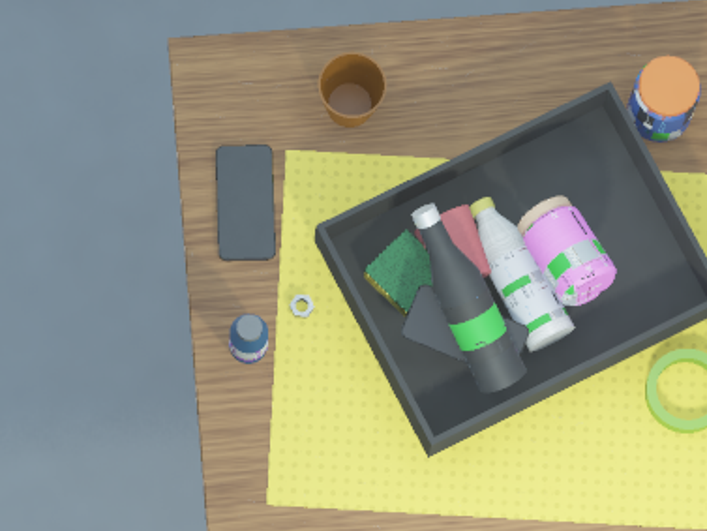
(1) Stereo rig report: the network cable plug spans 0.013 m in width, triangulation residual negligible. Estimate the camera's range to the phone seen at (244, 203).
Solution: 5.26 m
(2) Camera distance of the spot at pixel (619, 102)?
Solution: 5.24 m
